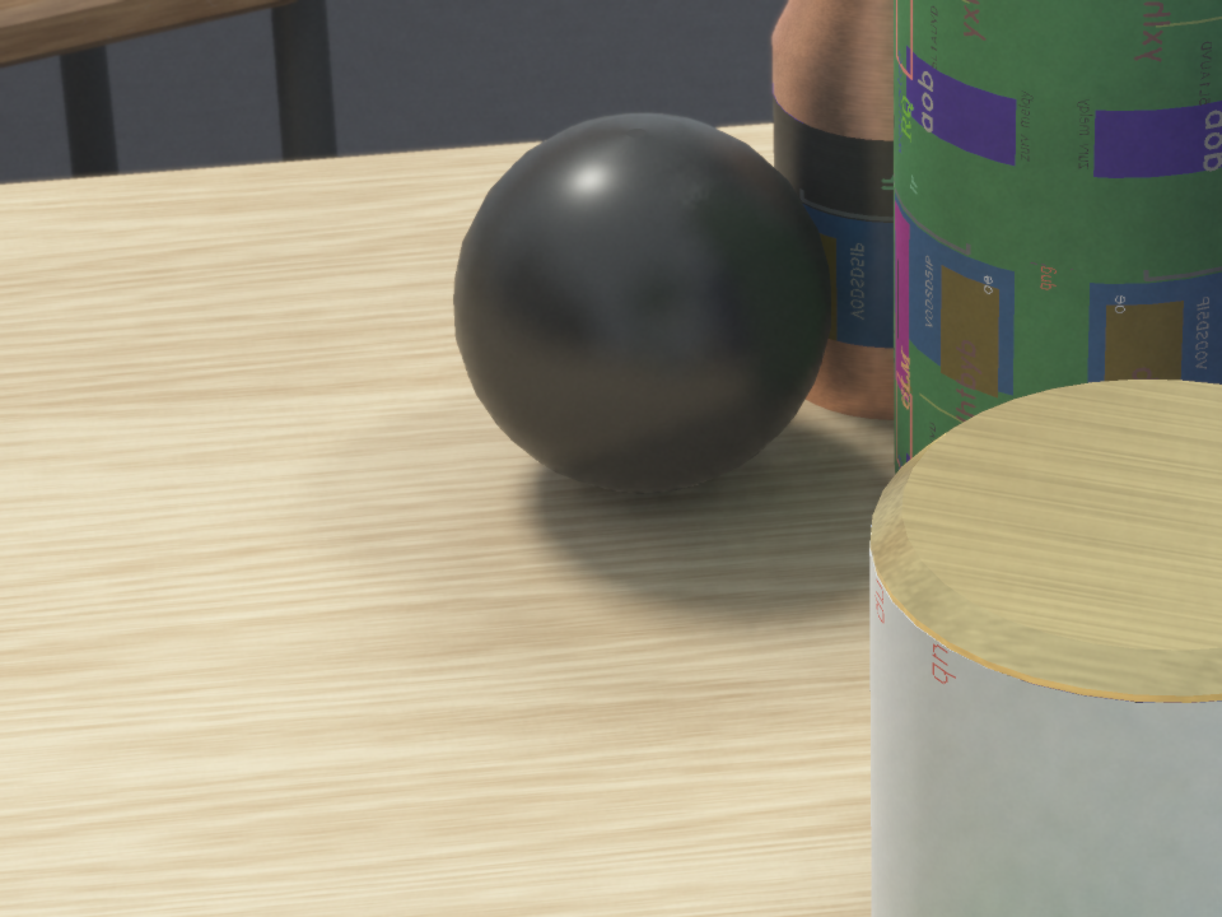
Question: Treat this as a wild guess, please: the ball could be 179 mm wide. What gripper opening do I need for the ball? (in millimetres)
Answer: It's about 65 mm across.

